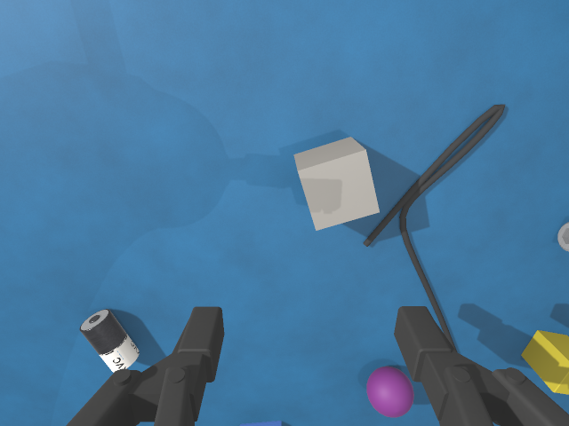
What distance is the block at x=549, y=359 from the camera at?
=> 30.4 cm.
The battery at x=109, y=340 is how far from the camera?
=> 28.3 cm.
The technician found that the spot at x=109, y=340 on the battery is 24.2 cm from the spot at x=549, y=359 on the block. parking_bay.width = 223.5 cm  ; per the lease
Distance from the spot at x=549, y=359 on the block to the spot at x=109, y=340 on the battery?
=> 24.2 cm.
